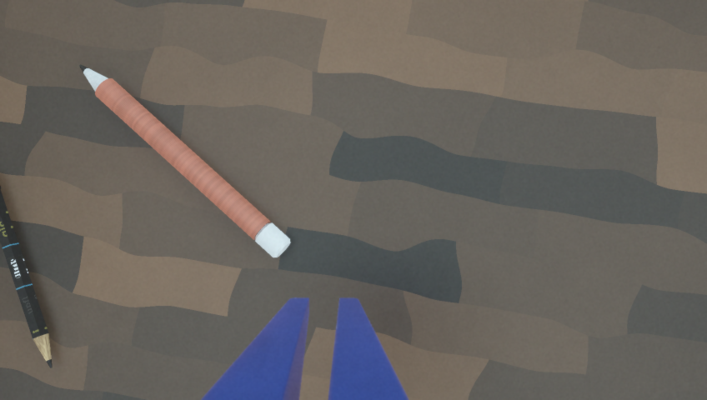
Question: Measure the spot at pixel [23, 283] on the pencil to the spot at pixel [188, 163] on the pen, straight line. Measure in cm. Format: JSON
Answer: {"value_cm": 9}

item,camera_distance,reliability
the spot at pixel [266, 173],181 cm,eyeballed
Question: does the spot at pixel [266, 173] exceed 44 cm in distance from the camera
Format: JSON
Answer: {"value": false}

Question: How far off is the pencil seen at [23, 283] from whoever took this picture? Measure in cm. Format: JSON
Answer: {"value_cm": 28}

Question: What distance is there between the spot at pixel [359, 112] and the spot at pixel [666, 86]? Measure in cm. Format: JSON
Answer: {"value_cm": 13}

